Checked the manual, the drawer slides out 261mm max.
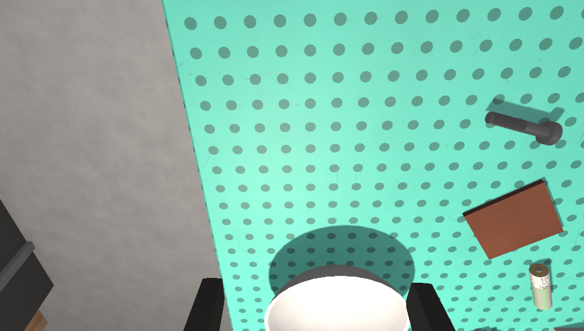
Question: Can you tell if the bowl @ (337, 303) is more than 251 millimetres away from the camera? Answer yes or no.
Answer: Yes

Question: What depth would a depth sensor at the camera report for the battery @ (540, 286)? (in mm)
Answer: 310 millimetres

